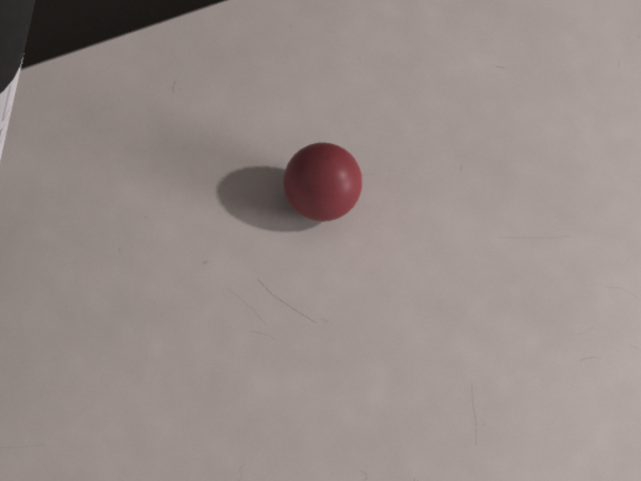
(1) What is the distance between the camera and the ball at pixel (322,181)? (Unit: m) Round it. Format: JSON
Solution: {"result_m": 1.4}
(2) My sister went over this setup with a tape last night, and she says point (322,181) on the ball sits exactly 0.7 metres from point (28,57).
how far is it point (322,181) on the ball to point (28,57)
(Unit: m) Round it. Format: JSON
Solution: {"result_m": 0.7}
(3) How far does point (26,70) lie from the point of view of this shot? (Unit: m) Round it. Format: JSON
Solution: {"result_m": 1.5}
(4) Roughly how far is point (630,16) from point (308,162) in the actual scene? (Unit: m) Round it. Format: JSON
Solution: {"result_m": 0.2}
